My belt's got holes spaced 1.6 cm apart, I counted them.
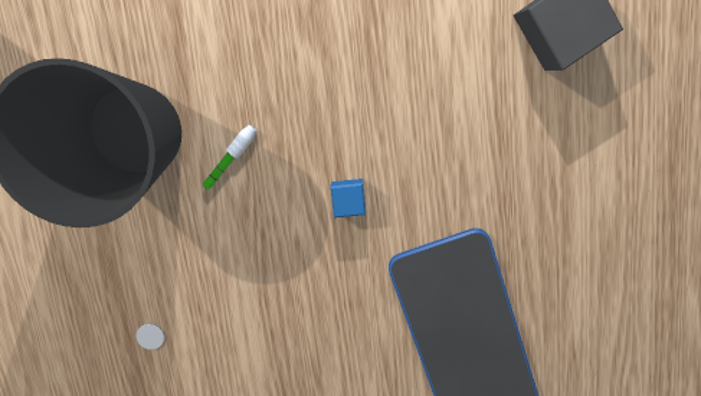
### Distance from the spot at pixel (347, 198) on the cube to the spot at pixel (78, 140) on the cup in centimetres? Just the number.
17.6

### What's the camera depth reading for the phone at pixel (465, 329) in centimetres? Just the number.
44.6

